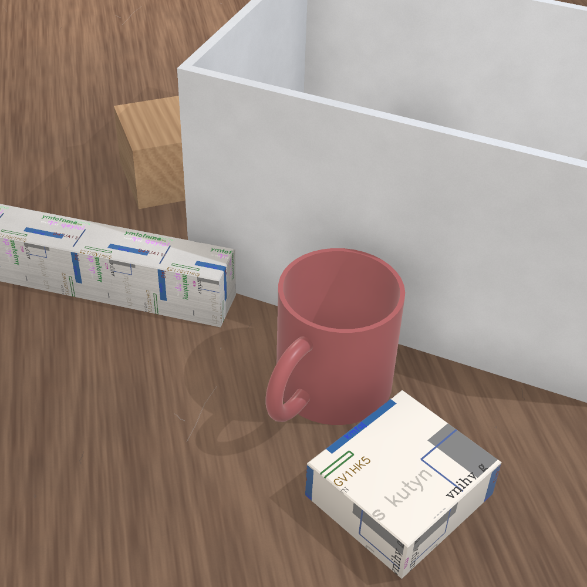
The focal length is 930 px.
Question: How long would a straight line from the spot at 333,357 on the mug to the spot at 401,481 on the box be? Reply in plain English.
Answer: They're about 0.081 m apart.

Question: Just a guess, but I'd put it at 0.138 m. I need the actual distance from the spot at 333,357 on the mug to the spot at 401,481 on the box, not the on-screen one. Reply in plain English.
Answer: Around 0.081 m, point to point.

